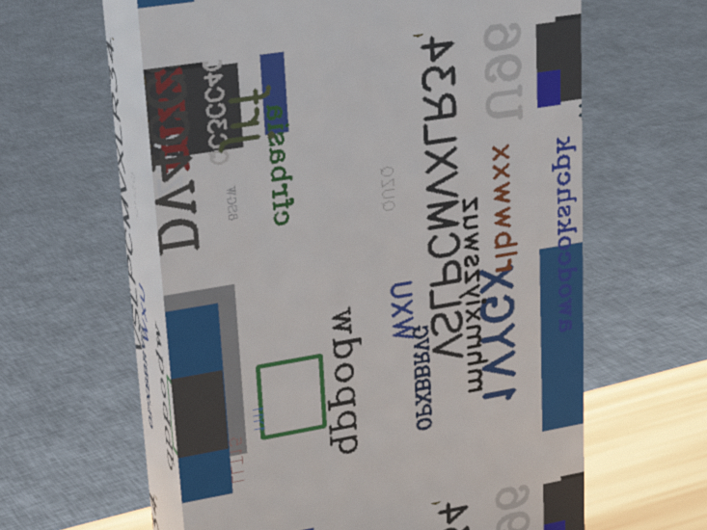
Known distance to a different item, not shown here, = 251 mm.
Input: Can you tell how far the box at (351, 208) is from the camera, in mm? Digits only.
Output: 393
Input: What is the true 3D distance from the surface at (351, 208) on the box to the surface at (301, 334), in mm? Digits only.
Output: 28
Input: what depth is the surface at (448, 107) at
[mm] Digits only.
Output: 392
